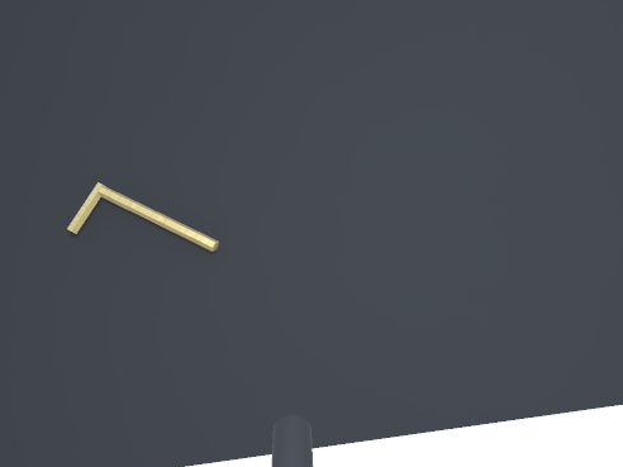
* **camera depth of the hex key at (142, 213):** 163 mm
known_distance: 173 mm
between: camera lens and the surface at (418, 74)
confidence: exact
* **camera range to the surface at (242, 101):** 177 mm
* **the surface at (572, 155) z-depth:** 158 mm
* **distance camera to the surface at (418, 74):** 173 mm
